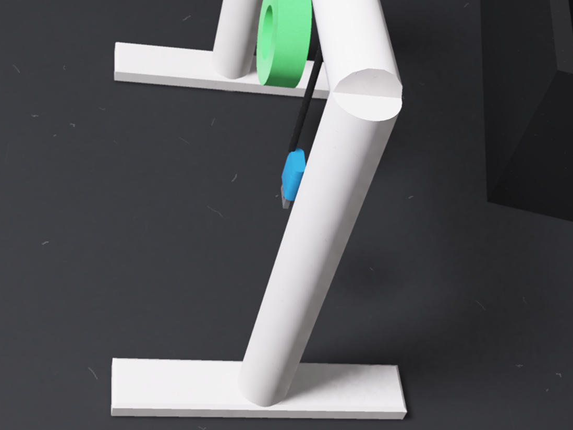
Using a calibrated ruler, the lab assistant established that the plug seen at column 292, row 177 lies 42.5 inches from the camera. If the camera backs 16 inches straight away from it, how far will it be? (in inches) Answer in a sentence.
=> That would be 58.5 inches.
